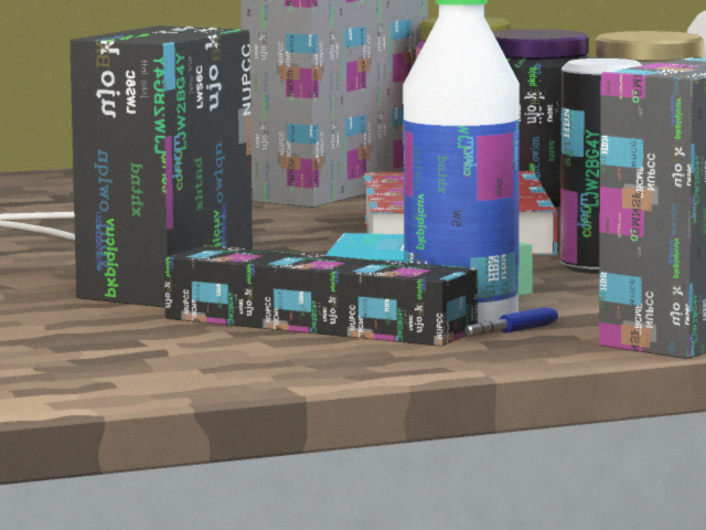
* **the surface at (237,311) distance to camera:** 1.7m
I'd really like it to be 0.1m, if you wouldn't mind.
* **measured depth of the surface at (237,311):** 1.7m
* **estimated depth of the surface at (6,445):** 1.4m
